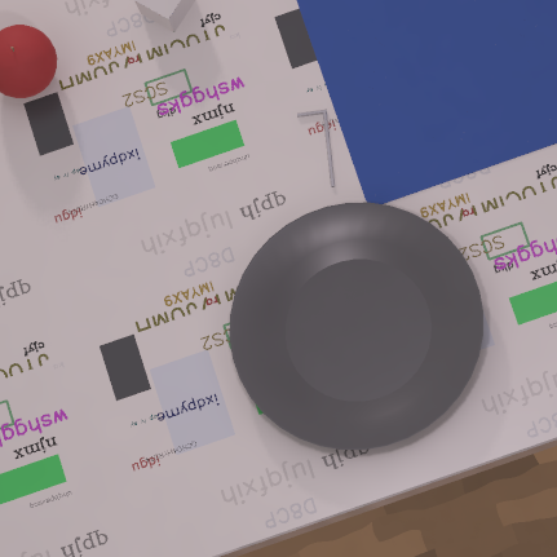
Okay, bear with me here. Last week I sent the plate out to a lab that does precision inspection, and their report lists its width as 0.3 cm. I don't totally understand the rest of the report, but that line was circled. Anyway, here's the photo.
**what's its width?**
That 0.3 cm doesn't fit this picture. I'd estimate 0.3 metres.

